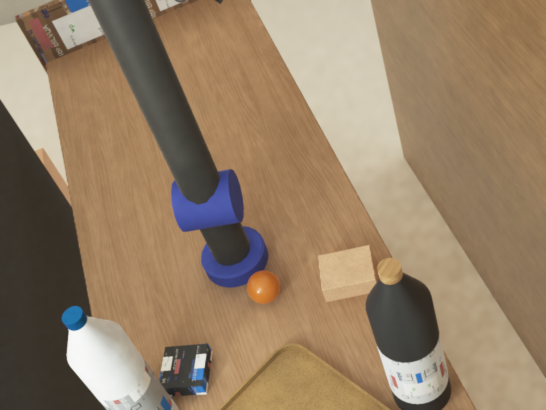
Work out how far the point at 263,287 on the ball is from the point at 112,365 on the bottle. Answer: 336 millimeters
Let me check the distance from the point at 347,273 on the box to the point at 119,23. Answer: 564 millimeters
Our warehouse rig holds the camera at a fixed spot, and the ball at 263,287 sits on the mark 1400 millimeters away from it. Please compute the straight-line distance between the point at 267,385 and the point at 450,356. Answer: 1022 millimeters
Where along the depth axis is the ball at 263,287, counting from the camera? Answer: 1400 millimeters
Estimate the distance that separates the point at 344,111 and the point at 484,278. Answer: 892 millimeters
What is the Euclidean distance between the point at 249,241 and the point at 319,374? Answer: 292 millimeters
